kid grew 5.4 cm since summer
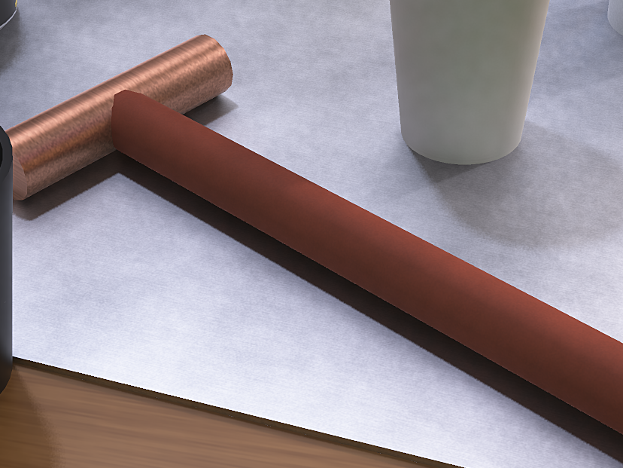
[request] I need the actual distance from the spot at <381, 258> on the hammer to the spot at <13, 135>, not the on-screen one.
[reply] roughly 15.7 cm
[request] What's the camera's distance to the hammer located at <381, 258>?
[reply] roughly 47.5 cm
